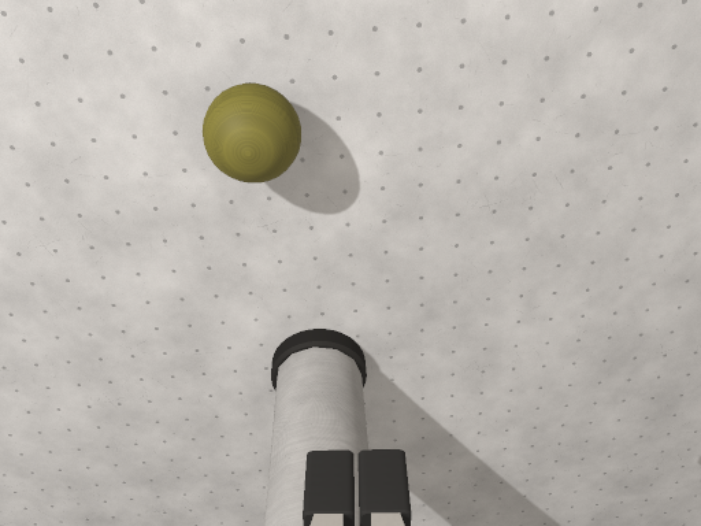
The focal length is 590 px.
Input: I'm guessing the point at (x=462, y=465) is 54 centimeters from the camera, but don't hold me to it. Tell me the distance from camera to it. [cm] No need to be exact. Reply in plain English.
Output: That's 67 centimeters.
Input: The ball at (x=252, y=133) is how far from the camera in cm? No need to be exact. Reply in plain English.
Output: Approximately 37 centimeters.
